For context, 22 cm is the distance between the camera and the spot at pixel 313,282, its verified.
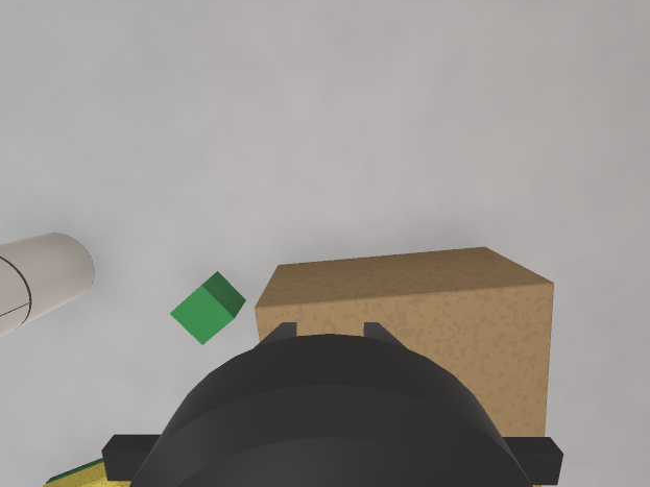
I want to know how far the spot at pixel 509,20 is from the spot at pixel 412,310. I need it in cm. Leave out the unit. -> 20.9
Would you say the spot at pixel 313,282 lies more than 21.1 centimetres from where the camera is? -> Yes.
